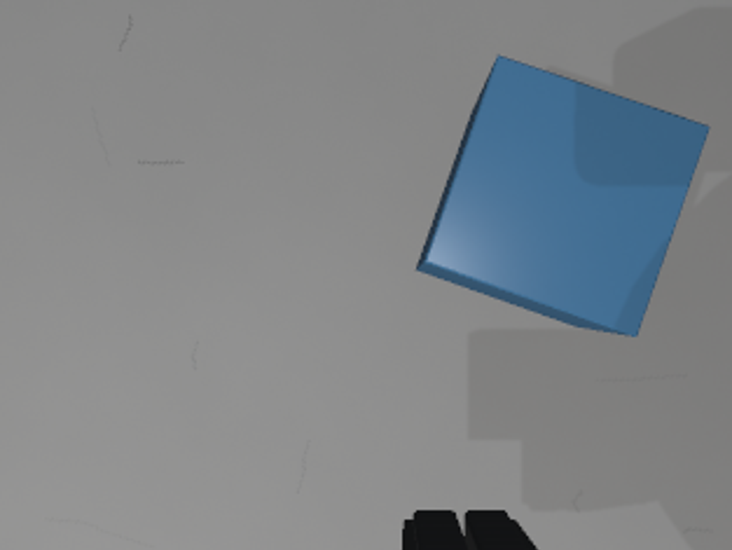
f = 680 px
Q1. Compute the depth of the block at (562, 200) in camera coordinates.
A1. Seen from the camera, the block at (562, 200) lies at a depth of 12.1 cm.

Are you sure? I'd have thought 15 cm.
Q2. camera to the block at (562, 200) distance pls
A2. The distance between the lens and the block at (562, 200) is 12.1 cm.

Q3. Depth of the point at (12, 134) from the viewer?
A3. The camera depth at the point at (12, 134) is 16.5 cm.

